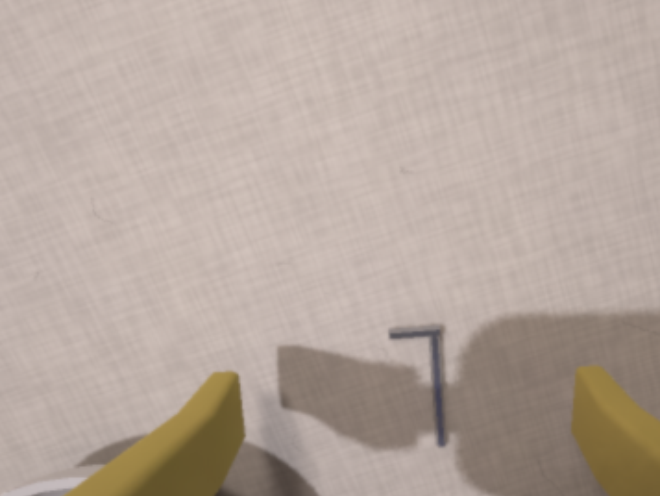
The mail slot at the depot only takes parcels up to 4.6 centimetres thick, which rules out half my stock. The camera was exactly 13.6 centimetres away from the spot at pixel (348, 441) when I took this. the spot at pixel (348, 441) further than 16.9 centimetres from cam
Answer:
no
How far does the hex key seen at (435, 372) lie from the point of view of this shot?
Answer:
approx. 12.7 centimetres
